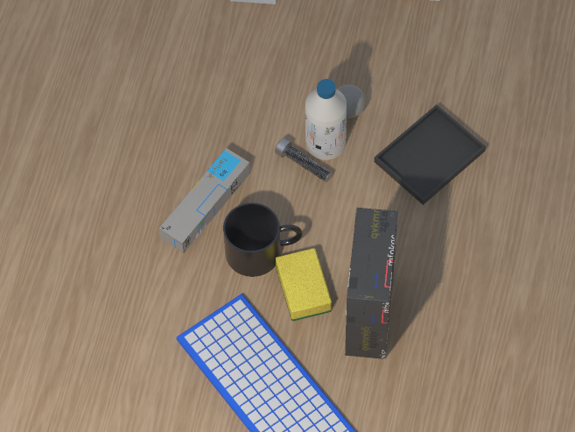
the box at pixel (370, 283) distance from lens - 3.2 metres
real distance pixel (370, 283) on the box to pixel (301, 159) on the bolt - 0.4 metres
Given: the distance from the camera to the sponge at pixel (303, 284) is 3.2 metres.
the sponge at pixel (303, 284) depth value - 3.2 metres
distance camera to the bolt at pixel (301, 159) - 3.3 metres
